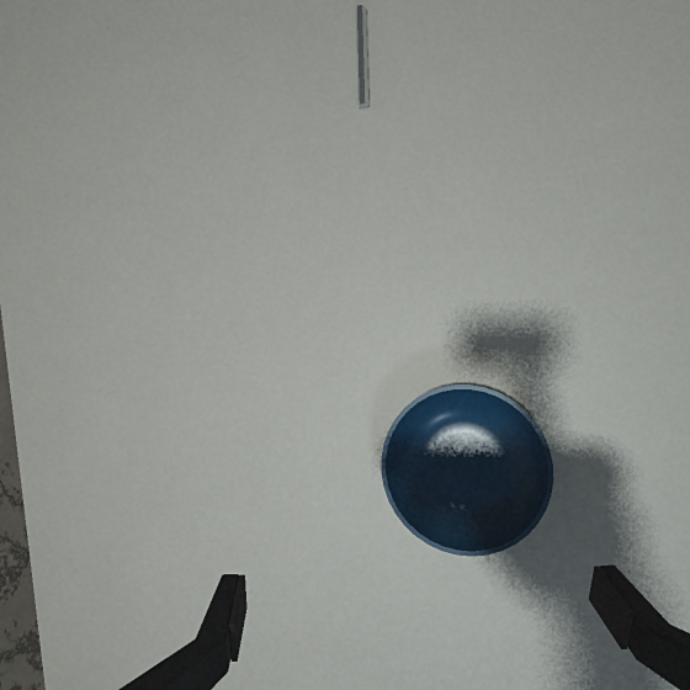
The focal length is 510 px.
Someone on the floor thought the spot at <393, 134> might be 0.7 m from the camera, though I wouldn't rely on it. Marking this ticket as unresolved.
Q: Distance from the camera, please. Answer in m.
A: 0.39 m
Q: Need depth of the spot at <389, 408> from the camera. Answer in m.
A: 0.365 m
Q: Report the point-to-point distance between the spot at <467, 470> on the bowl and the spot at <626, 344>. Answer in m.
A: 0.131 m
